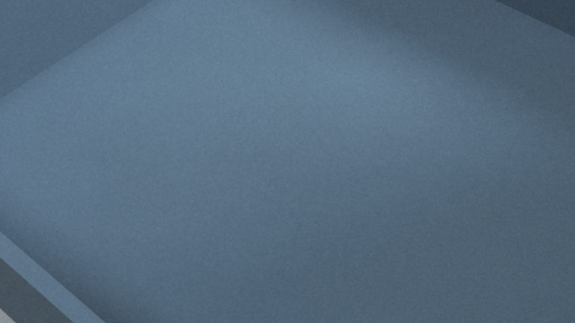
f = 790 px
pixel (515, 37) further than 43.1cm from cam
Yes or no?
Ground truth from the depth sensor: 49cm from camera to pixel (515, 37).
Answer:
yes
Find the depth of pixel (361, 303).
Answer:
36.2cm
